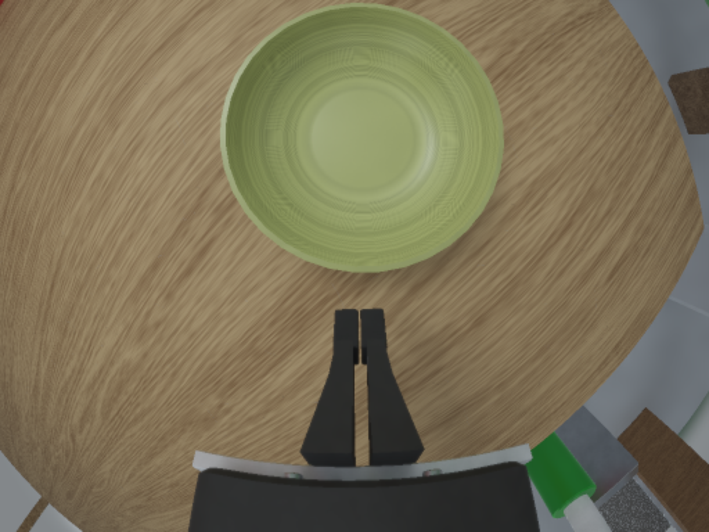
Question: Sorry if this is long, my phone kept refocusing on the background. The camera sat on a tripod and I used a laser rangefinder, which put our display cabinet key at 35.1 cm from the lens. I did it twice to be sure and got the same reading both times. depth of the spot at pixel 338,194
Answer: About 16.7 cm

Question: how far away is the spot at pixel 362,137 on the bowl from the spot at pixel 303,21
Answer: About 7.6 cm

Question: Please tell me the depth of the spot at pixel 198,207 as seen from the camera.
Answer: About 16.9 cm

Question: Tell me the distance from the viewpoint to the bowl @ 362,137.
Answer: About 15.9 cm

